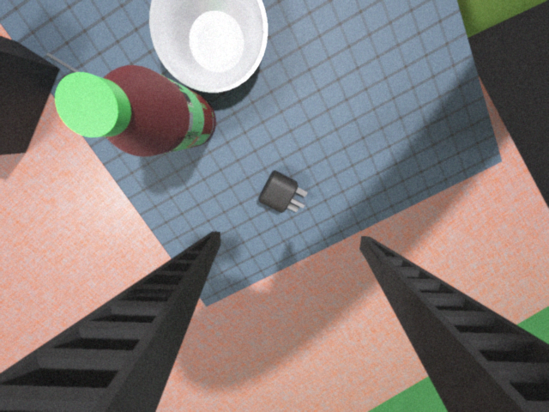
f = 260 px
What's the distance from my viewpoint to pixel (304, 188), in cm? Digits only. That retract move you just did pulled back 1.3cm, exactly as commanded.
32.2

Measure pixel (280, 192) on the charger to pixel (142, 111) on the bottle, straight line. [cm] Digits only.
16.6

